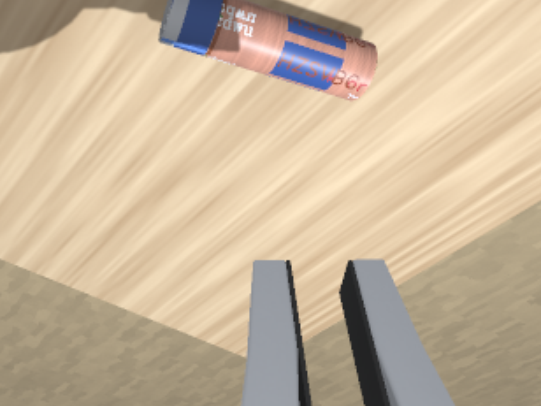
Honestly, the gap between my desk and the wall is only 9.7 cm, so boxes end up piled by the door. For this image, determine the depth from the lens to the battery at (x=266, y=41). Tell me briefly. Around 15.2 cm.
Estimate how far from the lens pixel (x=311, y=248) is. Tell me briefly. Roughly 26 cm.
